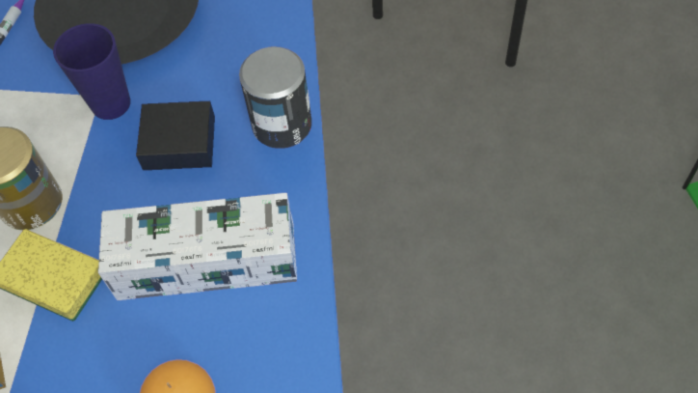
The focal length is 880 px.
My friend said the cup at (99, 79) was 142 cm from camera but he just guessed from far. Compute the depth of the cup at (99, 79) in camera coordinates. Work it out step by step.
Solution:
True span ~ 11.7 cm
Edges: (70, 28), (127, 108)
Apparent span = sqrt((127 - 70)**2 + (108 - 28)**2) = 98 px
Distance from the camera = focal length * true span / apparent span = 880 * 11.7 / 98 = 105.1 cm
